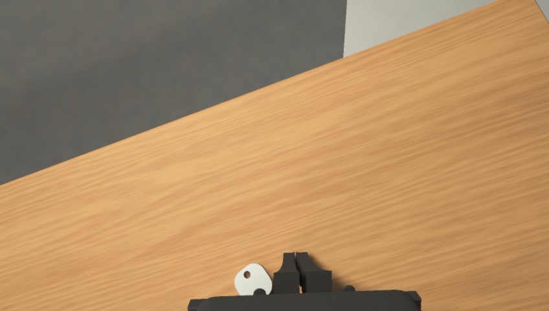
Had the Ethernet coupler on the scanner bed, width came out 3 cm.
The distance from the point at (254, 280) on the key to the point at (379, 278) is 6.5 cm.
